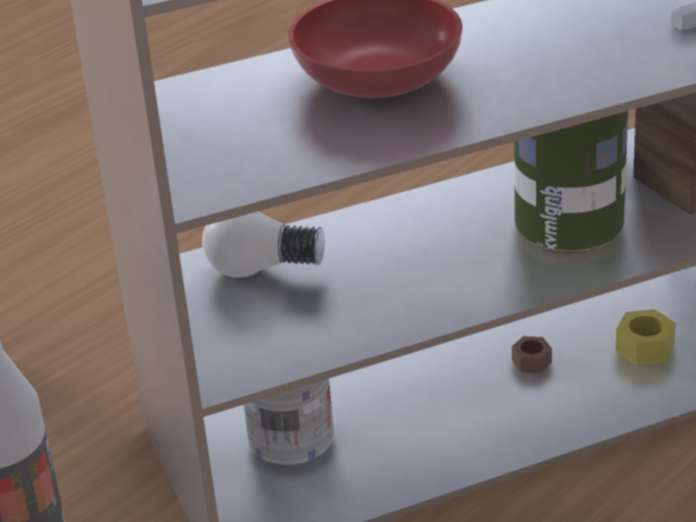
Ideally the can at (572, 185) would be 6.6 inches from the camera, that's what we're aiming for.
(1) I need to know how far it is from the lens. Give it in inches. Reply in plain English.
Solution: That's 42.5 inches.
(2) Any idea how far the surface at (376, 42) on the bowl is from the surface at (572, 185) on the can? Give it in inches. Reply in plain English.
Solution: Somewhere around 6.1 inches.
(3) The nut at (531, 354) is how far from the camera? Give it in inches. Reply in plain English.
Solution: Around 48.1 inches.
